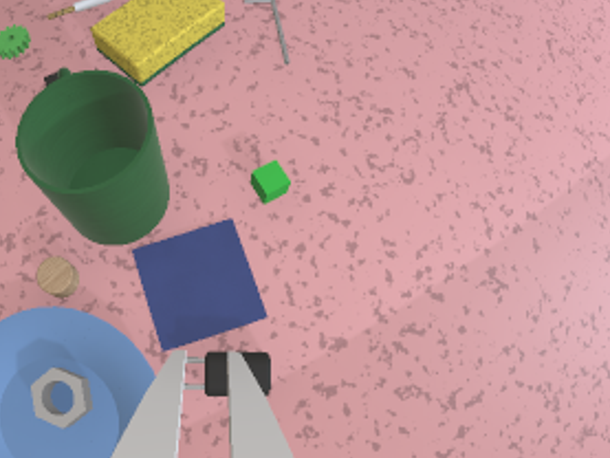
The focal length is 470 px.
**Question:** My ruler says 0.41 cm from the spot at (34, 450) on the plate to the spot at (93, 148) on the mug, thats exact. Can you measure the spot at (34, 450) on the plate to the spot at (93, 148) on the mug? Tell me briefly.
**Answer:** That 0.41 cm doesn't fit this picture. I'd estimate 24.3 cm.

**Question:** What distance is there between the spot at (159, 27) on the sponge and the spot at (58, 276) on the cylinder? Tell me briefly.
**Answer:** My estimate is 23 cm.

